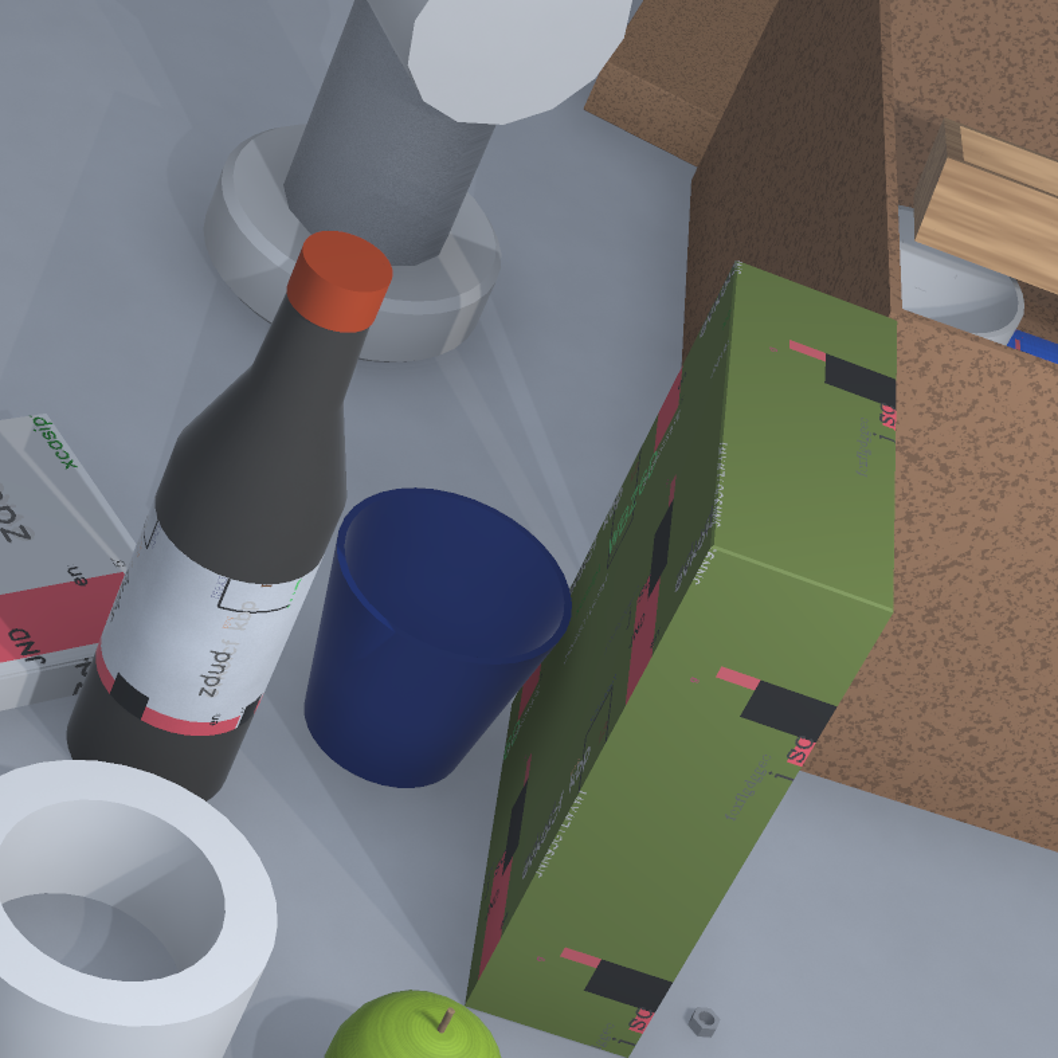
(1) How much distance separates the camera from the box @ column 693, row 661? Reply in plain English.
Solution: That's 998mm.
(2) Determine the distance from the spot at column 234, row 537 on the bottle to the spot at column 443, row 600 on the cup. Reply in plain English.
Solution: roughly 174mm
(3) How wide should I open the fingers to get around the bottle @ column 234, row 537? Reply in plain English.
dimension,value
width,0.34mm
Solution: 0.34mm can't be right. It looks like about 58mm.
